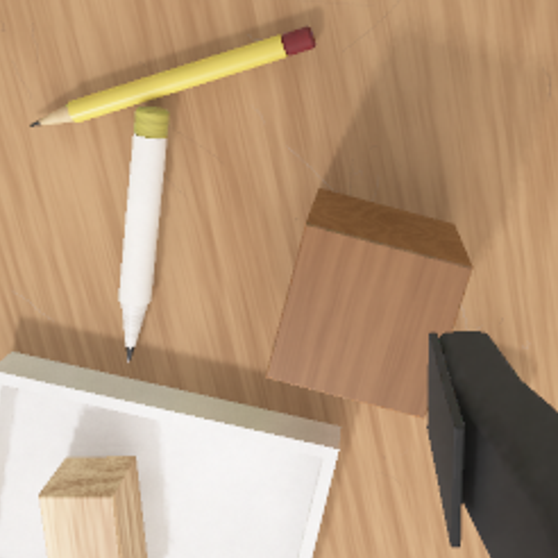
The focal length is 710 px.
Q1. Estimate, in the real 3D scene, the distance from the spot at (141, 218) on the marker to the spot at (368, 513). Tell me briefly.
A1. It comes to 6.1 in.

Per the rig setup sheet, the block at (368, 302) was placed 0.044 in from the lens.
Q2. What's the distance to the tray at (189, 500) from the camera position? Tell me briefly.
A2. Somewhere near 12.3 in.

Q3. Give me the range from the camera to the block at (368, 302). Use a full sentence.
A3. I think there's been a mix-up: it looks like 8.7 in, not 0.044 in.

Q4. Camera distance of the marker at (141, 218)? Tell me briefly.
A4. That's 10.5 in.

